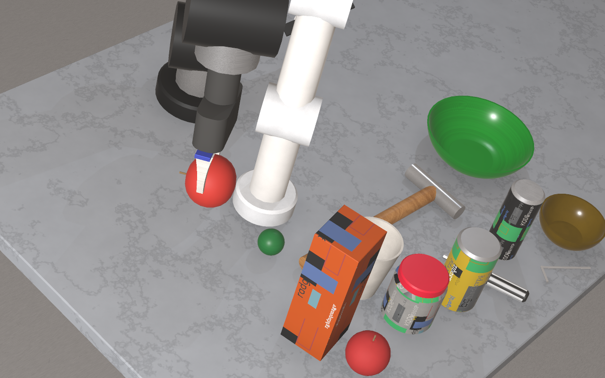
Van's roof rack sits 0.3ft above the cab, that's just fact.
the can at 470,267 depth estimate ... 5.4ft
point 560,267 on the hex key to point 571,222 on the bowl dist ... 0.4ft
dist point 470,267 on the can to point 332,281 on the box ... 0.8ft
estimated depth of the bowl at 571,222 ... 6.3ft
